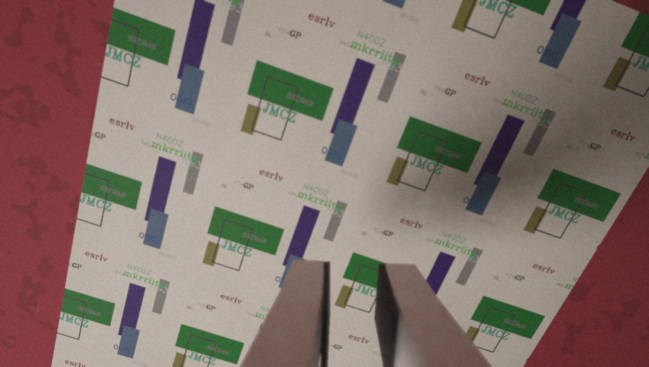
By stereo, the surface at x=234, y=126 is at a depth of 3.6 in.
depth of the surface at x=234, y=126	3.6 in
